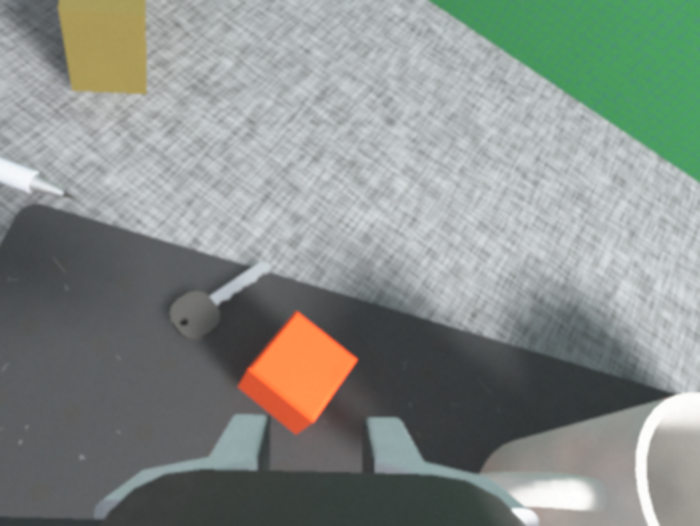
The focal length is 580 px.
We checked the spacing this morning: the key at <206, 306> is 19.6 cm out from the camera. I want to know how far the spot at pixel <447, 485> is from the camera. around 6.6 cm
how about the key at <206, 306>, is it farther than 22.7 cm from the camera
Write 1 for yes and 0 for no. 0
